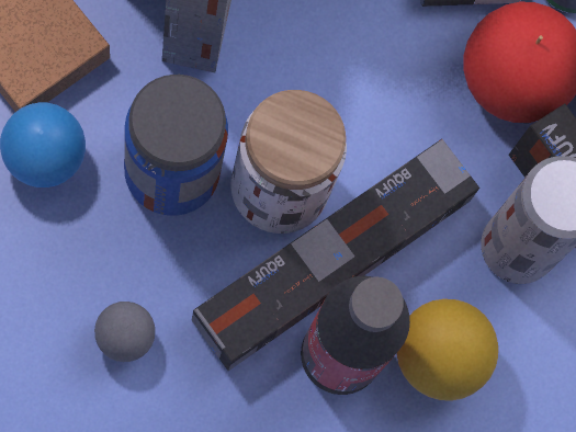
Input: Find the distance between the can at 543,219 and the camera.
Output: The camera is 104.5 centimeters from the can at 543,219.
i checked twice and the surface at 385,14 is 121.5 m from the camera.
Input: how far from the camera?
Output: About 121.5 centimeters, going by the photo. Is 121.5 m a typo?
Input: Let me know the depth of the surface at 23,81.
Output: Its depth is about 114.9 centimeters.
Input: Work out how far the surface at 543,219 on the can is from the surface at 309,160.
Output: About 14.8 centimeters, straight-line.
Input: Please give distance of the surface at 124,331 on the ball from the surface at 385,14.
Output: Approximately 30.2 centimeters.
